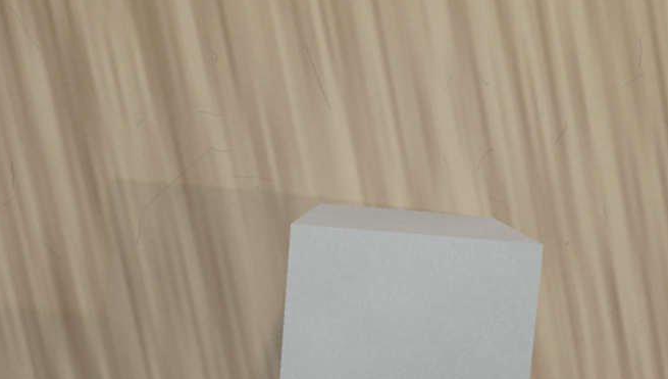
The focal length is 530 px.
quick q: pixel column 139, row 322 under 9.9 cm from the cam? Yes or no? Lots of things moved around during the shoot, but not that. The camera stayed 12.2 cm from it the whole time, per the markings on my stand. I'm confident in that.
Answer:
no
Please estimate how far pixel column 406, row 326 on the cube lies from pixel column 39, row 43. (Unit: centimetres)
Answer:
10 cm
